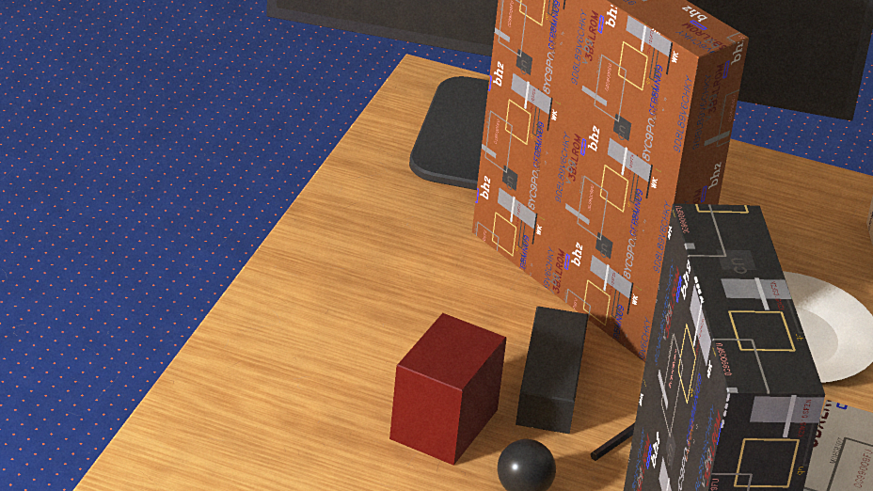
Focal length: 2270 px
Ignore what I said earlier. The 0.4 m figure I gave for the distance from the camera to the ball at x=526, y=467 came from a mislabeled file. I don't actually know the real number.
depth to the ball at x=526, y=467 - 1.6 m
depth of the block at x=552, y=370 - 1.7 m
